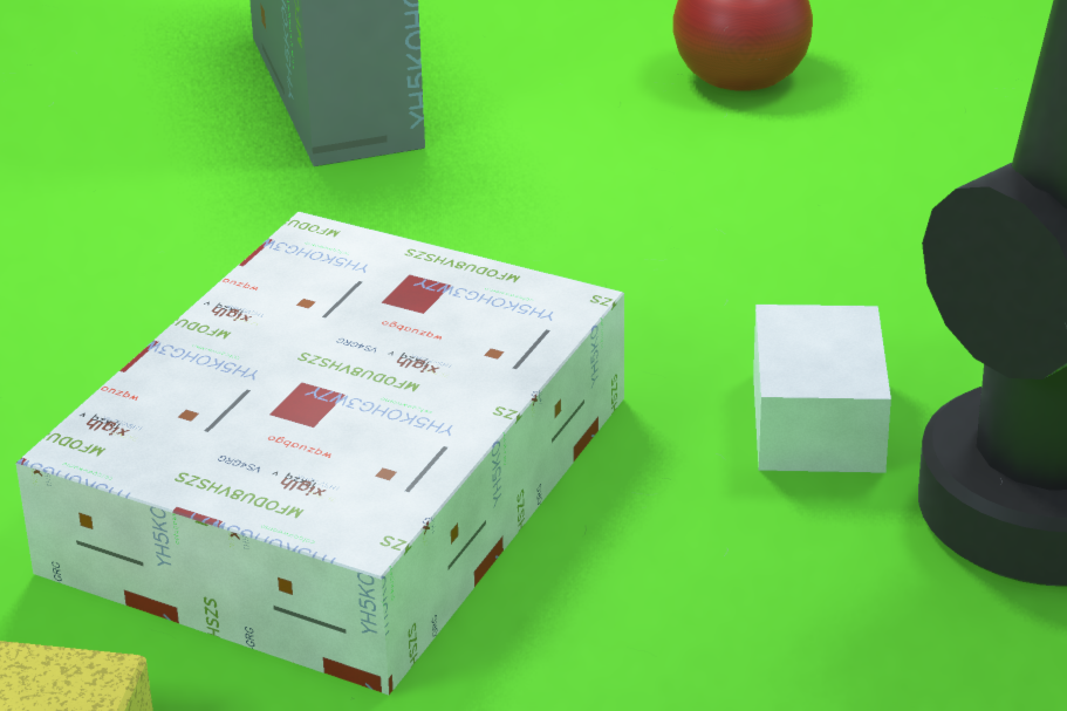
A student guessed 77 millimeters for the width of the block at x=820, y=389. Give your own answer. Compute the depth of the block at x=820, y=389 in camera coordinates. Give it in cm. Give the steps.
Physical size ≈ 5.8 cm
Endpoints: (754, 388), (888, 388)
Size in pixels = 888 − 754 = 134 px
Focal length ≈ 2340 px
Depth = focal length × physical size ÷ size in pixels = 2340 × 5.8 ÷ 134 = 101.3 cm
